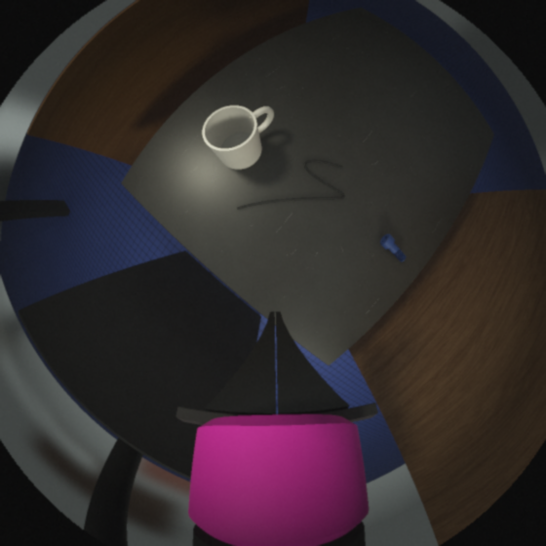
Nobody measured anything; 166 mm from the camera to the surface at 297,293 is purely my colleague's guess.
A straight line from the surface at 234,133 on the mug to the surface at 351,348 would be 753 mm long.
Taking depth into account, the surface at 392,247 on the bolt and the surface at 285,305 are 217 mm apart.
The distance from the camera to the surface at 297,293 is 341 mm.
